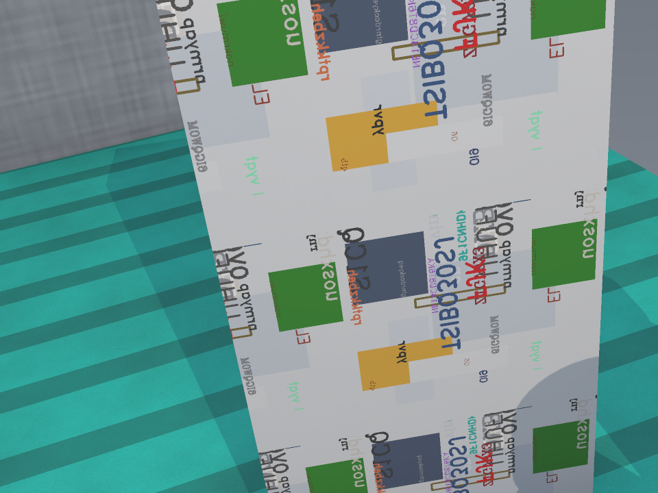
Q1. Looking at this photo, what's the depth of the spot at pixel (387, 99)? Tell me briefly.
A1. Maybe 18 cm.

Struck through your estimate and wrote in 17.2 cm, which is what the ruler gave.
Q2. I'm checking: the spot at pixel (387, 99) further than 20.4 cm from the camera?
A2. no

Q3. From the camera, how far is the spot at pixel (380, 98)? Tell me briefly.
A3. Depth: 17.2 cm.

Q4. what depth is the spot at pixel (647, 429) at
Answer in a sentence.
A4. The camera is 26.7 cm from the spot at pixel (647, 429).

